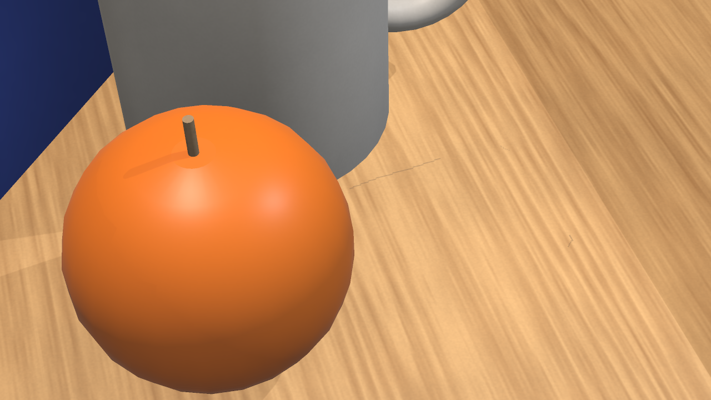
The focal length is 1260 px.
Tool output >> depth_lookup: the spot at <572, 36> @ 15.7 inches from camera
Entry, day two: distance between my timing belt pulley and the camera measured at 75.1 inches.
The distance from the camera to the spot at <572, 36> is 15.7 inches.
